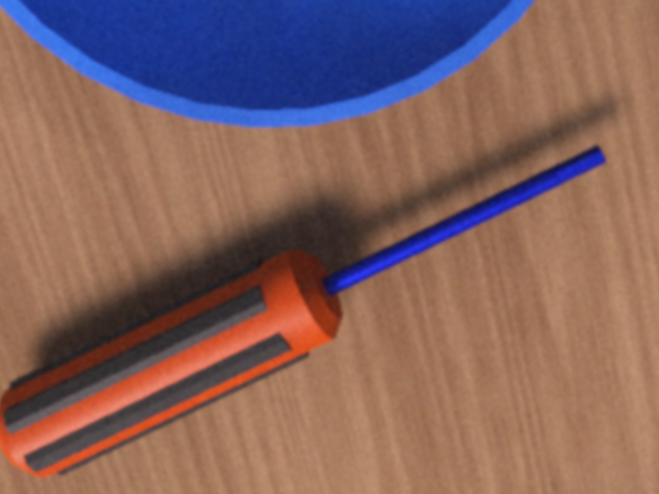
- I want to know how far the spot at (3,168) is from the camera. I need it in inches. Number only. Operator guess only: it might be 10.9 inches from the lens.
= 8.2
